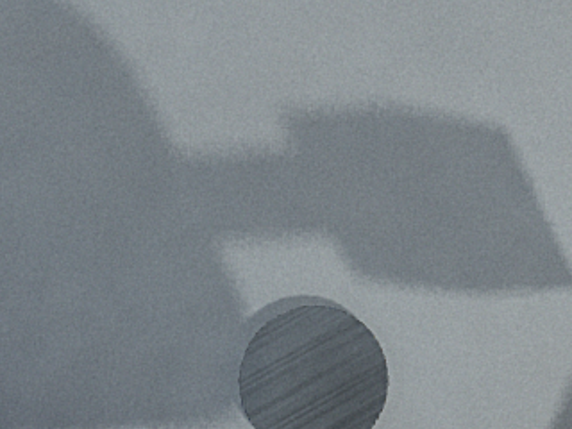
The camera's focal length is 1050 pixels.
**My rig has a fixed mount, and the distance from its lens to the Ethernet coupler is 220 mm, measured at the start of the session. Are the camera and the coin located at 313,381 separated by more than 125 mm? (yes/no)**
yes

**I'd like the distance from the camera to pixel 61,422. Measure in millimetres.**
166

